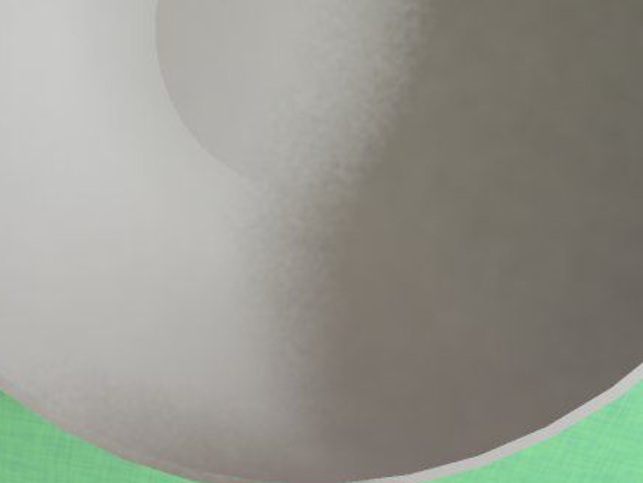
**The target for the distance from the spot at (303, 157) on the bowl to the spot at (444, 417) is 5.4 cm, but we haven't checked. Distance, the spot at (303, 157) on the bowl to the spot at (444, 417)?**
About 7.3 cm

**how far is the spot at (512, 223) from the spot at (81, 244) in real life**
About 10.5 cm

